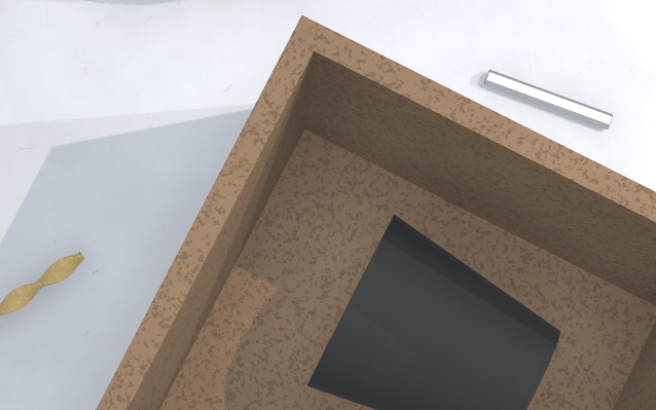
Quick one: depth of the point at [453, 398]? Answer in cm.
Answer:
87.2 centimetres.
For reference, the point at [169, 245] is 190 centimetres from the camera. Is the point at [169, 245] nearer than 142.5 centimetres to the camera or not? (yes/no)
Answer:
No.
